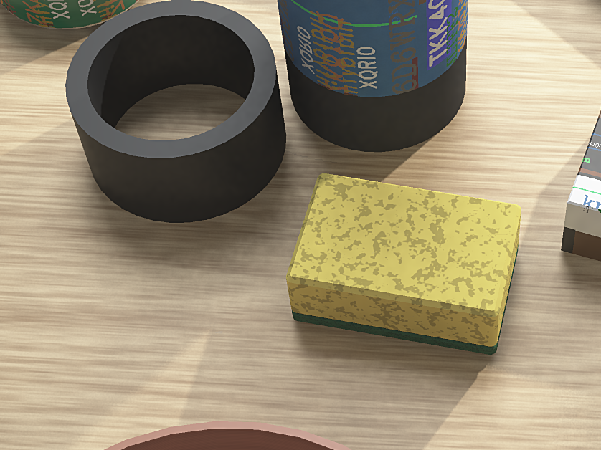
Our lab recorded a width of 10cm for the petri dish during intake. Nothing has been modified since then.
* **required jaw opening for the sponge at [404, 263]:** 6.7cm.
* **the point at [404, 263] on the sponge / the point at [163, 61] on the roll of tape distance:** 17.7cm.
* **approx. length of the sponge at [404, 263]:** 9.4cm.
